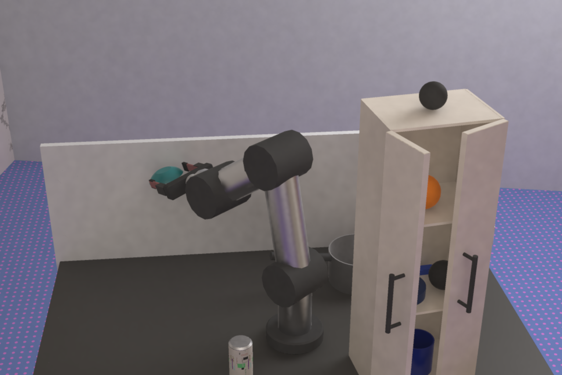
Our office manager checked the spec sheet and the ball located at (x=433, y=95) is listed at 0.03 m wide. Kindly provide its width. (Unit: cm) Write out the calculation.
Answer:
Physical size = 3.0 cm, as given
So the width is 3.0 cm.
